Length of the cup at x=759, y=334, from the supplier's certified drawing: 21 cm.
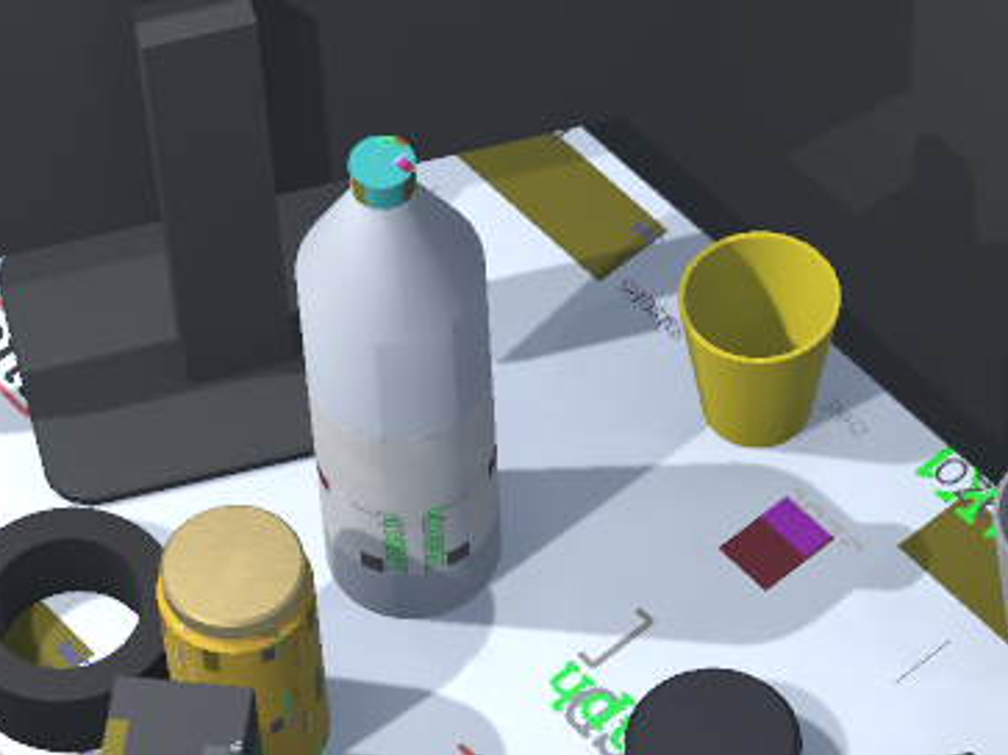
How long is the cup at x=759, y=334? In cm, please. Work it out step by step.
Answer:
Real size ≈ 21.0 cm (given)
So the length is 21.0 cm.
